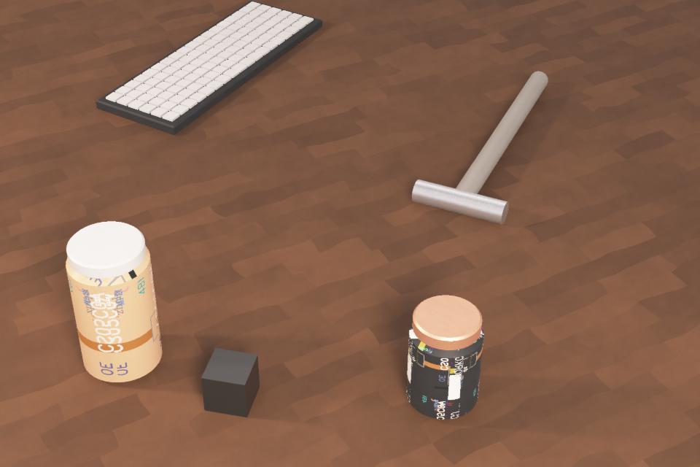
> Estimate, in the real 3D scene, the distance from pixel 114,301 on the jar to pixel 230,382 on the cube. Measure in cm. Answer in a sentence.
It's about 13 cm.
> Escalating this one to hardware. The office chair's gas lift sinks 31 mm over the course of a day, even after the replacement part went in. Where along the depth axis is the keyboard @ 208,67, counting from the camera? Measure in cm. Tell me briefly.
Estimated at 159.5 cm.
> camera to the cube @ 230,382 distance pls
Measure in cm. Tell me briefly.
About 106.3 cm.
